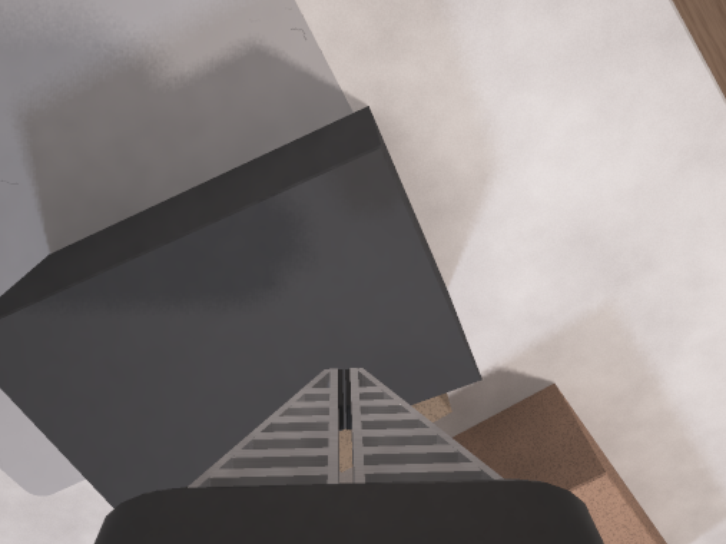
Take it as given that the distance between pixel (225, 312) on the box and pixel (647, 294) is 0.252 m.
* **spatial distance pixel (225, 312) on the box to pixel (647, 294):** 0.252 m
